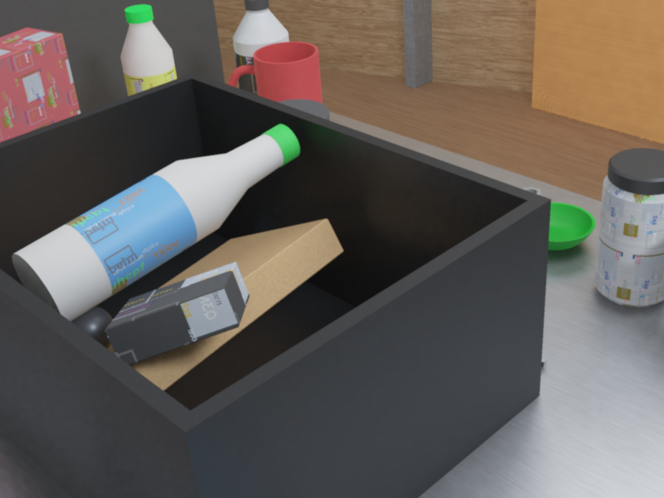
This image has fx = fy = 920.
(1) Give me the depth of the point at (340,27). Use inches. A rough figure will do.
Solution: 142in
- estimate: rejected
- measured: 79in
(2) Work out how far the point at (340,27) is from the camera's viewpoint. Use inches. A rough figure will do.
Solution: 79in
